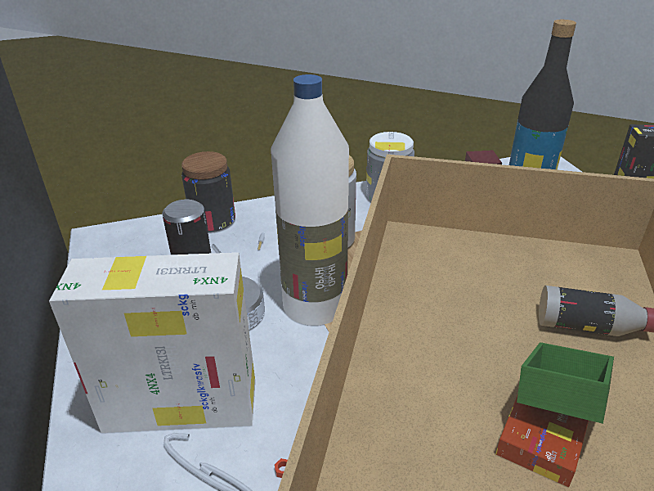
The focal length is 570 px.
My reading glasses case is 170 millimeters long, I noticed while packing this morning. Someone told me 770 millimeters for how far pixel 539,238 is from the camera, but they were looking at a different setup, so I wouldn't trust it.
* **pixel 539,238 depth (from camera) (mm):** 889
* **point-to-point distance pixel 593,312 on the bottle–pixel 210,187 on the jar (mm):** 560
